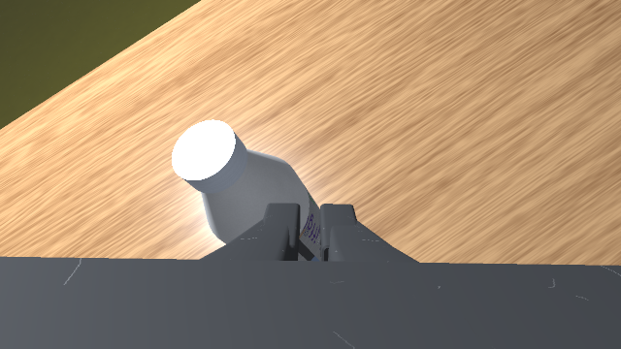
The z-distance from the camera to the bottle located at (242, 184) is 17.5 centimetres.
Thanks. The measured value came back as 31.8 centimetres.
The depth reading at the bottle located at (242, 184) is 31.8 centimetres.
